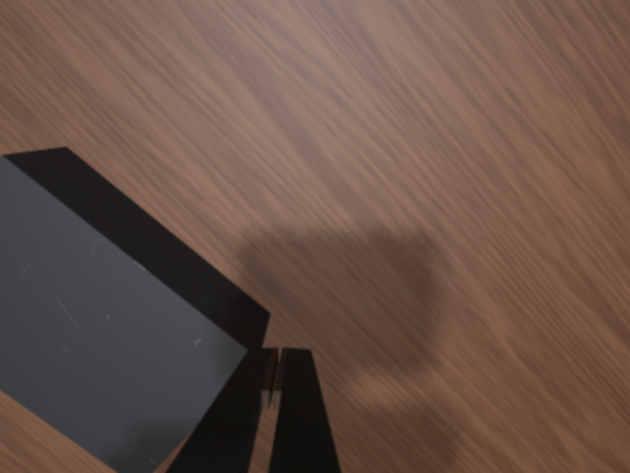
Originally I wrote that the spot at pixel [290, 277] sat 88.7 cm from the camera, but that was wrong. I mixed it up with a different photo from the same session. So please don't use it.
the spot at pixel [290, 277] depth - 17.7 cm
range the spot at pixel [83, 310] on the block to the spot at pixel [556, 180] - 15.2 cm
